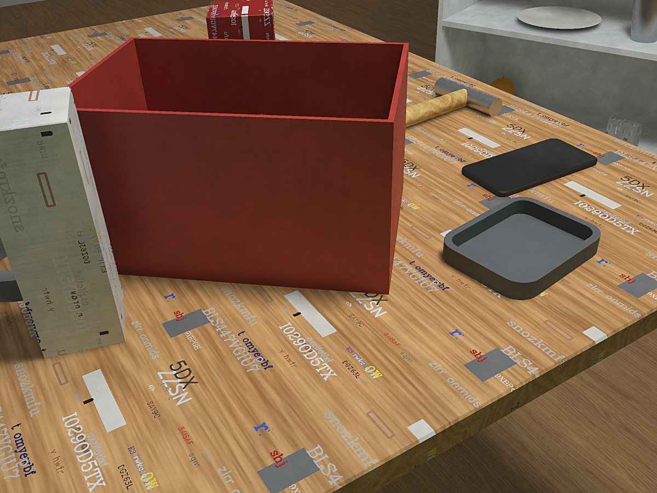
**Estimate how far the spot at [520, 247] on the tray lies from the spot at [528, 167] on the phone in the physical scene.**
Somewhere around 16.6 cm.

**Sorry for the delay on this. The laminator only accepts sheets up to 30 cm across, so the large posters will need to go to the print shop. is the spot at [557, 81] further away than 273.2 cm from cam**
No.

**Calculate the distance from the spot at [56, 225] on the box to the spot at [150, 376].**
Around 13.9 cm.

